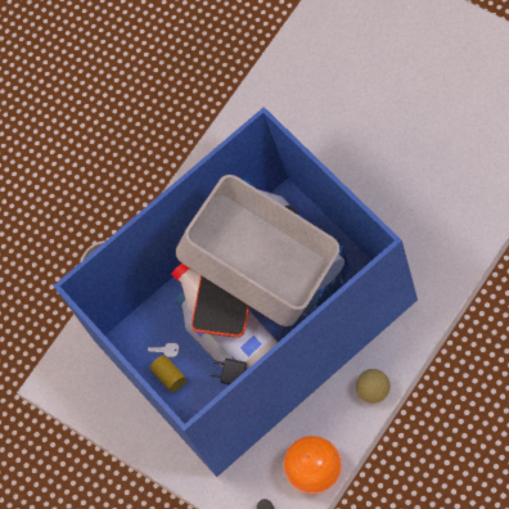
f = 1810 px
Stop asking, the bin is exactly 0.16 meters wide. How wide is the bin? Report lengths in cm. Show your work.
True span = 16.0 cm (given)
Answer: 16.0 cm
